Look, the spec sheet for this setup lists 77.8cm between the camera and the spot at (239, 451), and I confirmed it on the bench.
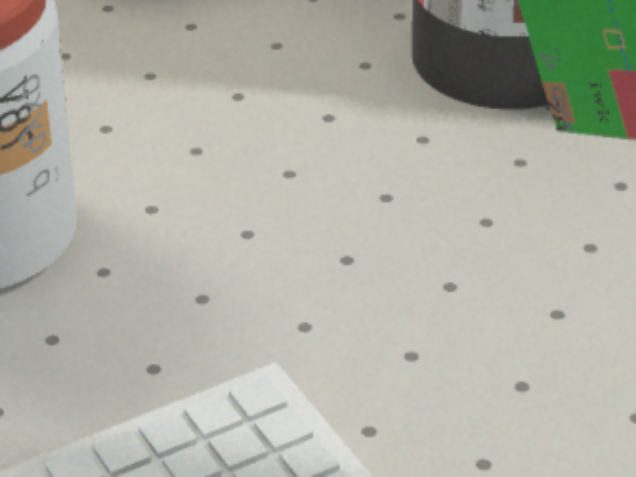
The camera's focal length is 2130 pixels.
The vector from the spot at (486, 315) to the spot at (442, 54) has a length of 15.7cm.
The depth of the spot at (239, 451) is 77.8cm.
